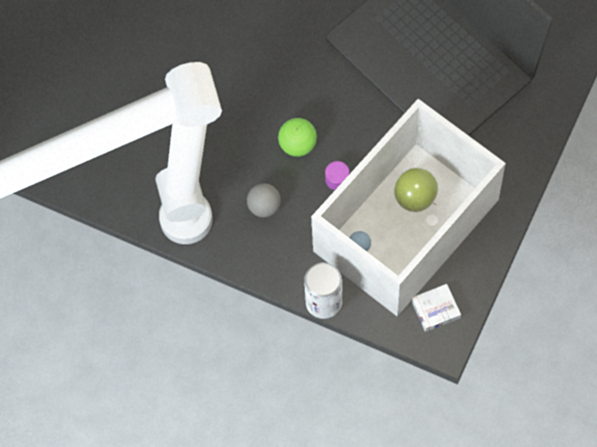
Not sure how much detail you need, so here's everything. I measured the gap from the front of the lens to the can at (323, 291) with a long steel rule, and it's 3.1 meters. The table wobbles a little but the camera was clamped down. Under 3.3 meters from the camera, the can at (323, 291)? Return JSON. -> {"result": true}
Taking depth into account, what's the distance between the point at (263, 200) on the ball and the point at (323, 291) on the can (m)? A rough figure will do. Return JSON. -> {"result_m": 0.2}
